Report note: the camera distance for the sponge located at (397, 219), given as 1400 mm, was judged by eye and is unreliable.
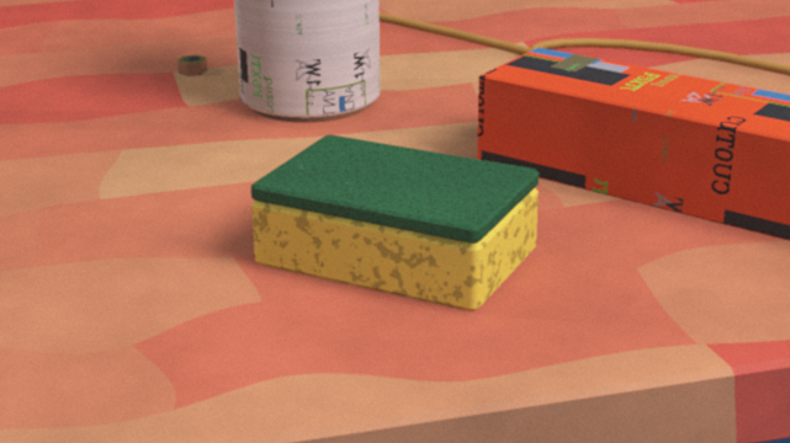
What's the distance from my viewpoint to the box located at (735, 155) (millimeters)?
483 mm
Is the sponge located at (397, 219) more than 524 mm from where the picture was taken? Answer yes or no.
No
